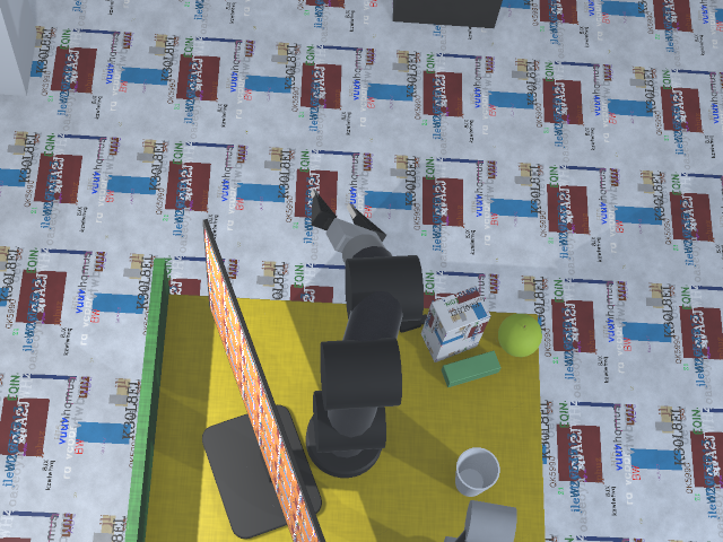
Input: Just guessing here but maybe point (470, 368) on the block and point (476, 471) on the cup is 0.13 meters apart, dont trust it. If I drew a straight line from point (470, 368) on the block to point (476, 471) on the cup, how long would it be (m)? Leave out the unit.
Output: 0.19
